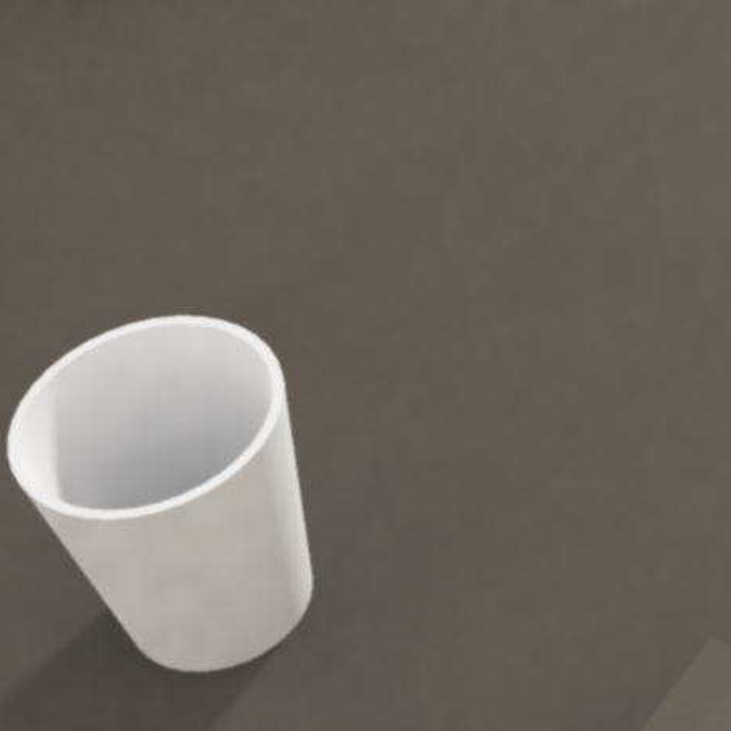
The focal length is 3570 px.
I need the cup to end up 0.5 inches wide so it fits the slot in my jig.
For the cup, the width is 2.9 inches.
